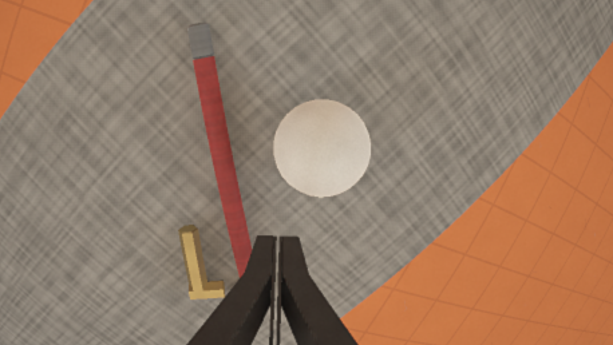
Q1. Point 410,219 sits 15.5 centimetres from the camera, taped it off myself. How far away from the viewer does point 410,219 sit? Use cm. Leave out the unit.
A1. 15.5

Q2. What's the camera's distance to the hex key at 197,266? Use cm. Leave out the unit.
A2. 13.8

